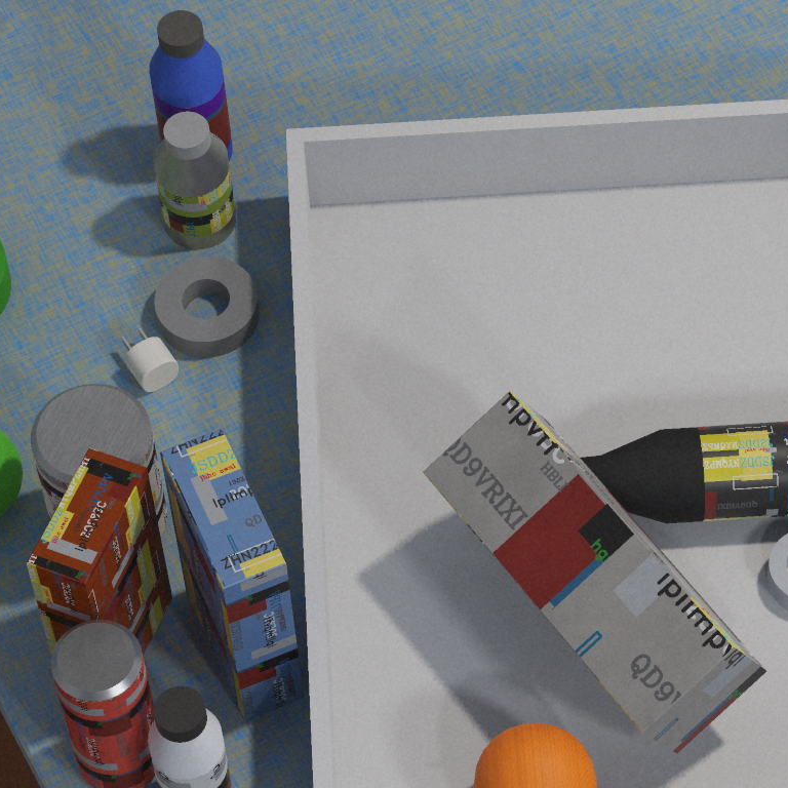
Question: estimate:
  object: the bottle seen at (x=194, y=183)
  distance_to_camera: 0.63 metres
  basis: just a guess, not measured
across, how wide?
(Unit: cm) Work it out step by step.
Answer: Distance from the camera: about 208.5 cm
Edge pixels: (157, 186), (230, 174)
Apparent span = sqrt((230 - 157)^2 + (186 - 174)^2) = 74 px
Focal length: about 3150 px
Actual span = distance from the camera * apparent span / focal length = 208.5 * 74 / 3150 = 4.9 cm
